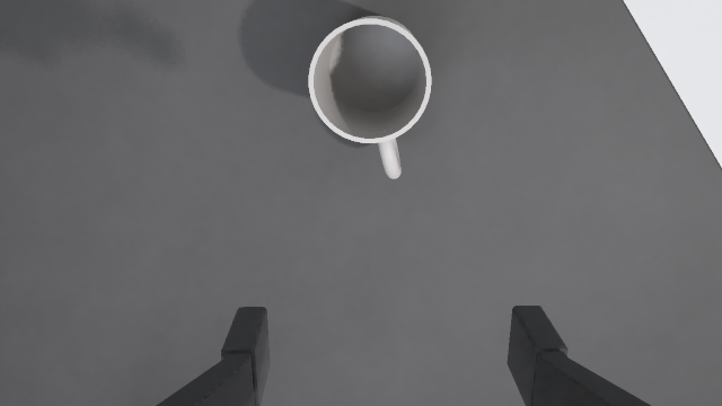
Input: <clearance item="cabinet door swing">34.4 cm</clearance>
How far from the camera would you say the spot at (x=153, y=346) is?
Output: 52.7 cm
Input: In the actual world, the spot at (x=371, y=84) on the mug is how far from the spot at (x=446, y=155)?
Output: 8.3 cm
